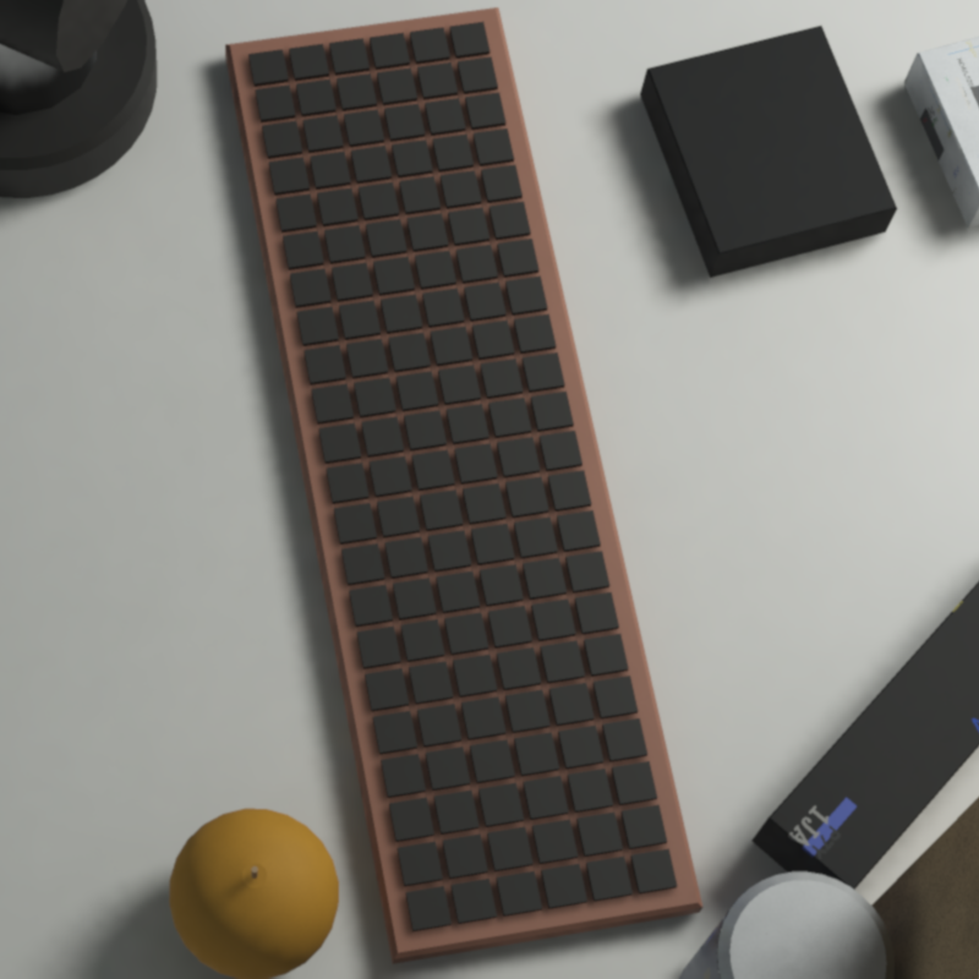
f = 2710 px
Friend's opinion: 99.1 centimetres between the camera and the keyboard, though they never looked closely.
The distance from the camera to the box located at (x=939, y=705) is 112.6 centimetres.
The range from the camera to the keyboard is 117.9 centimetres.
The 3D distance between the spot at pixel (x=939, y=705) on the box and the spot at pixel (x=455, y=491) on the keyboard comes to 22.3 centimetres.
